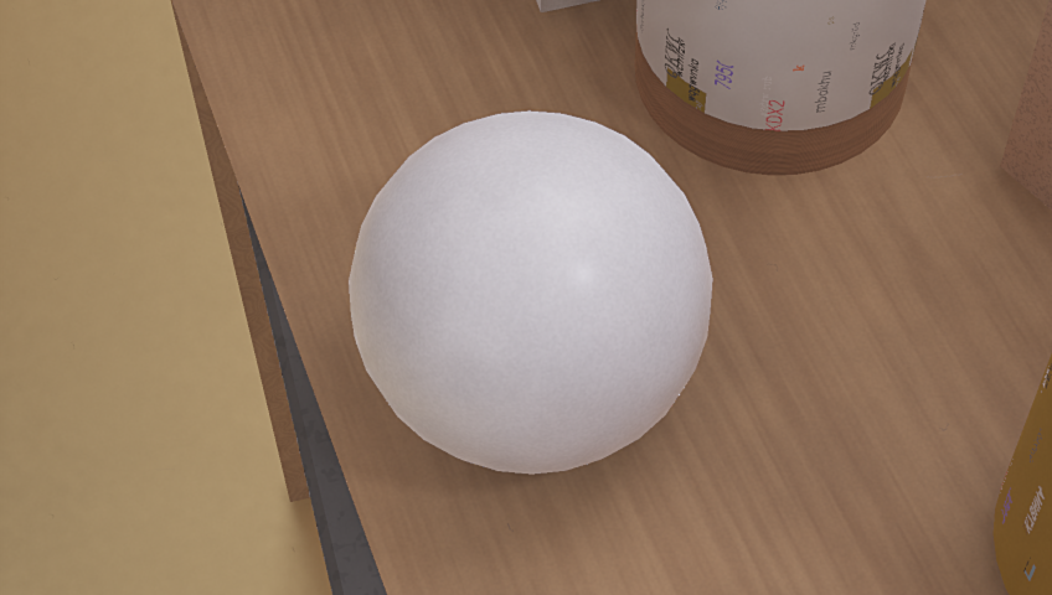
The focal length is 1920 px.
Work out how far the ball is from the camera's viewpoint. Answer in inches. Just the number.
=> 12.7
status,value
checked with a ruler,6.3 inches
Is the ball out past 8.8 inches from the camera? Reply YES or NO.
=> NO
